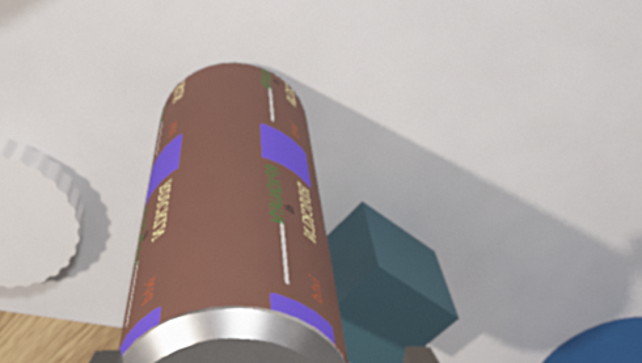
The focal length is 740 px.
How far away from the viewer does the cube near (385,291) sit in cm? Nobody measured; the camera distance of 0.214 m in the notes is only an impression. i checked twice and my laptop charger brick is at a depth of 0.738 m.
26.4 centimetres
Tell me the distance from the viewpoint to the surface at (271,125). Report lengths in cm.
22.1 centimetres
